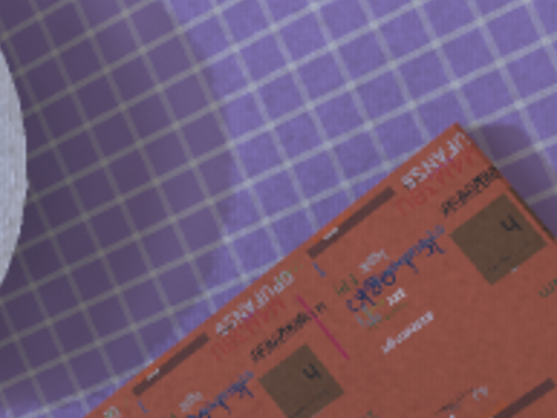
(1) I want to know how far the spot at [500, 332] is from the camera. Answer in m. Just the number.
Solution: 0.239
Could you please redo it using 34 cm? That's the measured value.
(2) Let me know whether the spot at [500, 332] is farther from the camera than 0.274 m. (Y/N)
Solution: Y.
